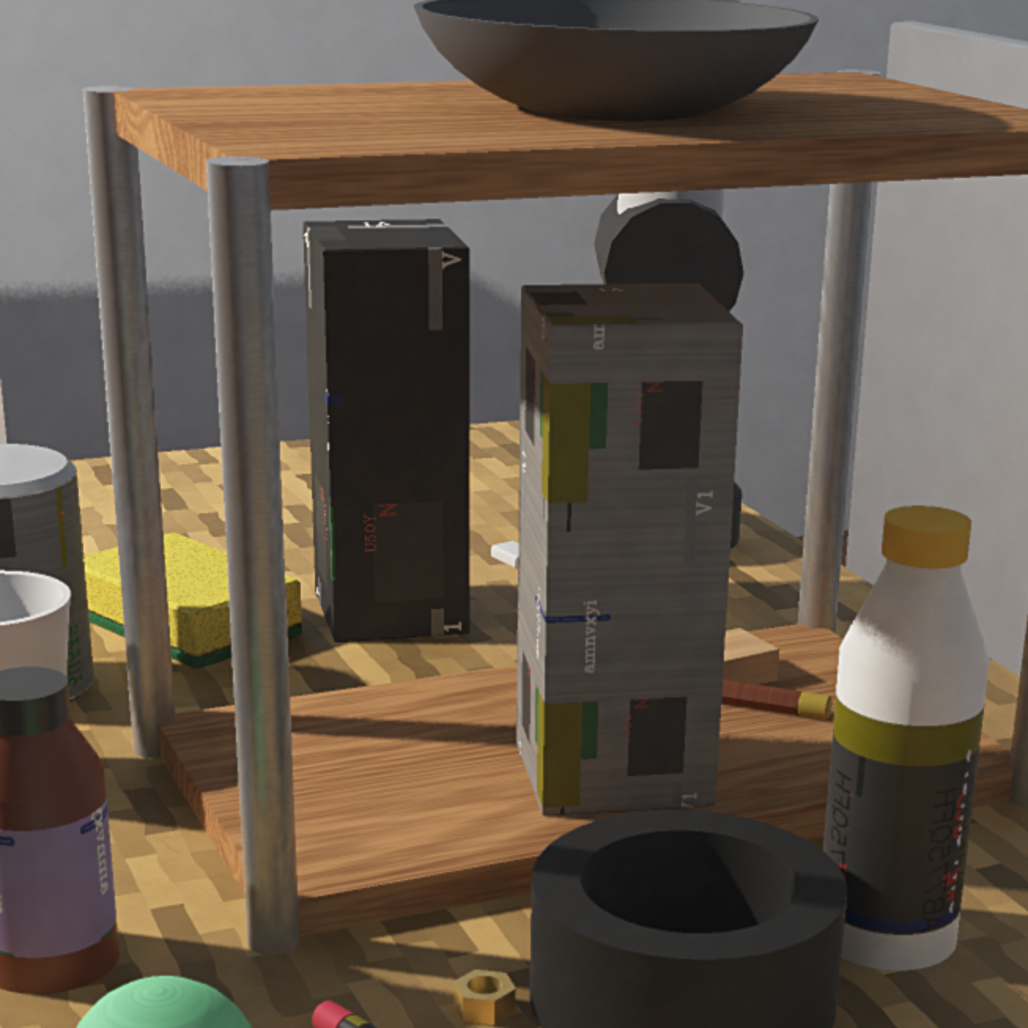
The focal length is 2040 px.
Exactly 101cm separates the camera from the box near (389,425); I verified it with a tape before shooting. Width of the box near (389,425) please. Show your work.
Distance from the camera = 101.0 cm (as stated)
Opposite edges: (311, 432), (470, 426)
Apparent size = sqrt((470 - 311)^2 + (432 - 426)^2) = 159 px
Real size = distance from the camera * apparent size / focal length = 101.0 * 159 / 2040 = 7.9 cm
